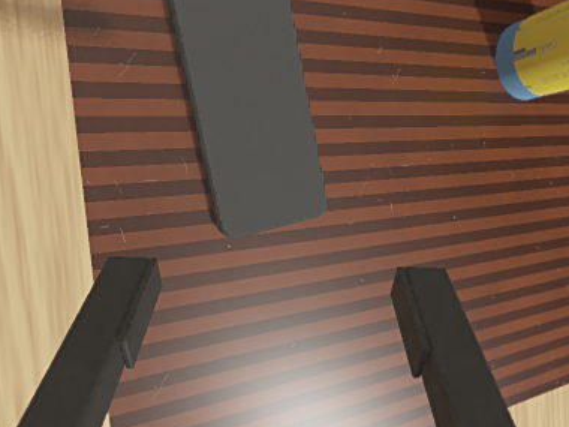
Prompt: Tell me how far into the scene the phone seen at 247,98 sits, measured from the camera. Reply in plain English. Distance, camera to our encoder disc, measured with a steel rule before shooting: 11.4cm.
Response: The camera is separated from the phone seen at 247,98 by 23.5cm.

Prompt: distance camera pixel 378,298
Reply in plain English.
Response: The z-distance from the camera to pixel 378,298 is 28.4cm.

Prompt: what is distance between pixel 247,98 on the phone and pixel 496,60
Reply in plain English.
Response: Going straight from pixel 247,98 on the phone to pixel 496,60 covers 21cm.

